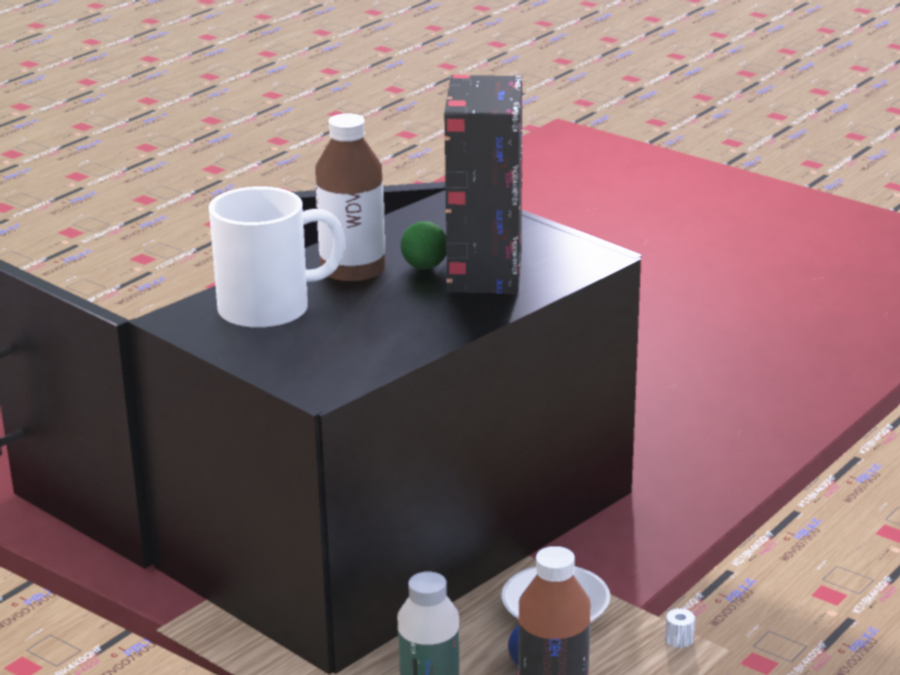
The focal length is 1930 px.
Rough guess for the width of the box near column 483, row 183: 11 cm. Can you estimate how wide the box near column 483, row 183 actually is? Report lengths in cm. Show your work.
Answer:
Distance ~ 164.3 cm
Edge pixels: (446, 184), (521, 184)
Span in pixels = 521 - 446 = 75 px
Actual span = distance * span in pixels / focal length = 164.3 * 75 / 1930 = 6.4 cm
